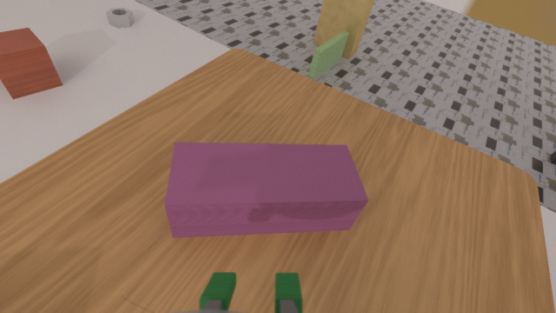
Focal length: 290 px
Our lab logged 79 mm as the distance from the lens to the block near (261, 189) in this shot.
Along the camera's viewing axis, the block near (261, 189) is 79 mm out.
